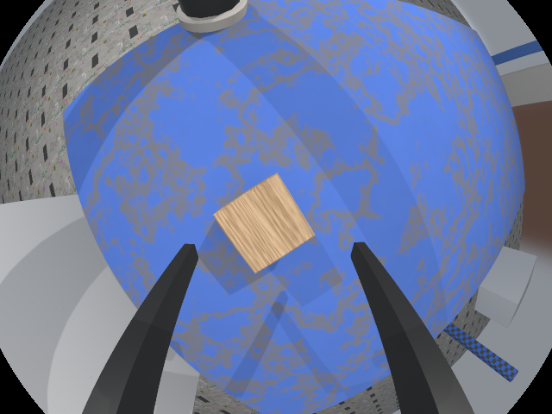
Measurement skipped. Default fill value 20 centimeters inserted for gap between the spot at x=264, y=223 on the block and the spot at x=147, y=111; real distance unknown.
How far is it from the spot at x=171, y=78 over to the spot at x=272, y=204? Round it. 18 centimeters
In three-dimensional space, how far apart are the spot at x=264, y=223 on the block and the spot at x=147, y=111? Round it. 18 centimeters
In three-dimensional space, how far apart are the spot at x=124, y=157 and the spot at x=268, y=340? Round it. 28 centimeters
